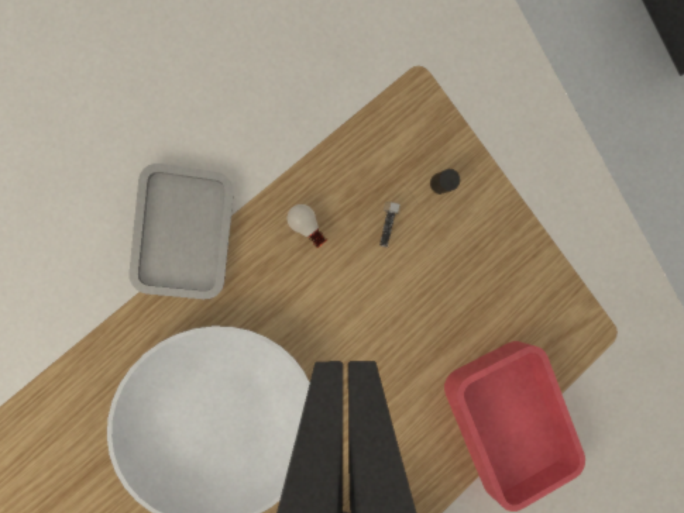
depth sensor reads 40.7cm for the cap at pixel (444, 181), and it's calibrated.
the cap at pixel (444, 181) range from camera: 40.7cm.
